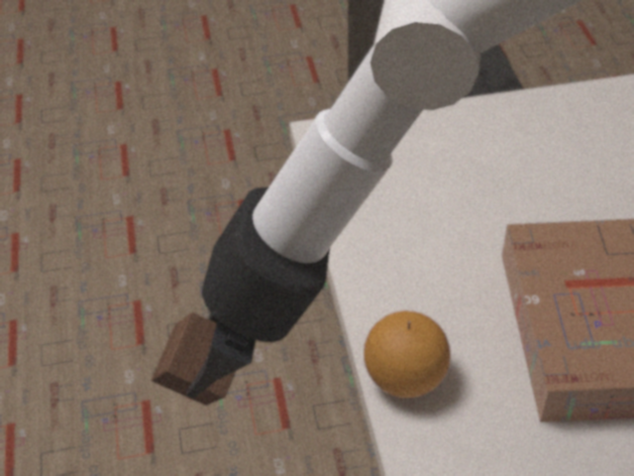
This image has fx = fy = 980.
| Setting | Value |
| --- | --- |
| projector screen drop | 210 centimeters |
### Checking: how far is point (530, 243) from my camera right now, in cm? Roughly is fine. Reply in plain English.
Roughly 100 centimeters.

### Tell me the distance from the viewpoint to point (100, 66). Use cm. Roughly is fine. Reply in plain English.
Roughly 264 centimeters from the viewpoint.

